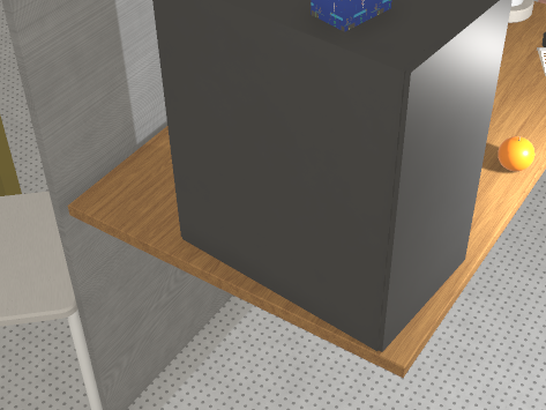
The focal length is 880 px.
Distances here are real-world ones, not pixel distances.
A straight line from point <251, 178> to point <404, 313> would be 35 cm long.
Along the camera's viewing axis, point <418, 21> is 123 cm out.
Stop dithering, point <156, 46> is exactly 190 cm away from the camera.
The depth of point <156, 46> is 190 cm.
